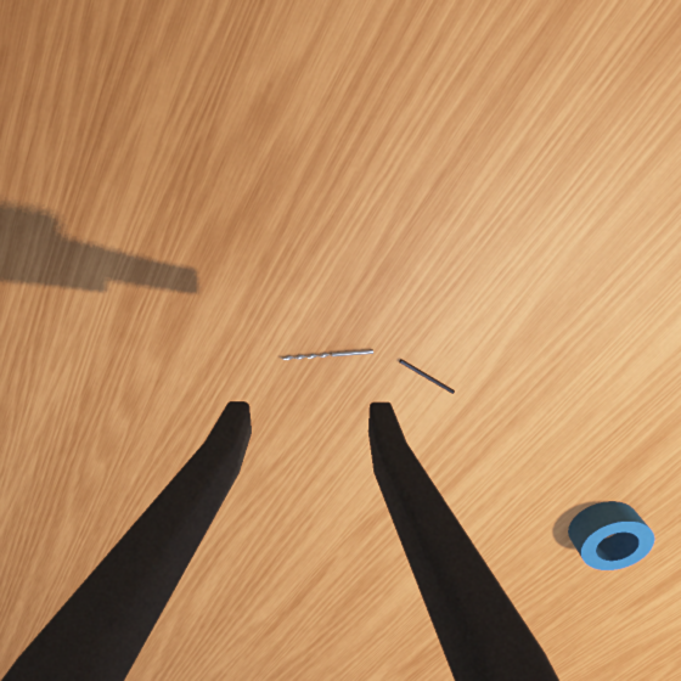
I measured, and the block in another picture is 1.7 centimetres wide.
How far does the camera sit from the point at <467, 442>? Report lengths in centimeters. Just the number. 28.3
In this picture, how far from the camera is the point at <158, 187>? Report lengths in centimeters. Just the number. 21.2
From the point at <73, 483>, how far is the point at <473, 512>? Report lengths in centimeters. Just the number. 30.9
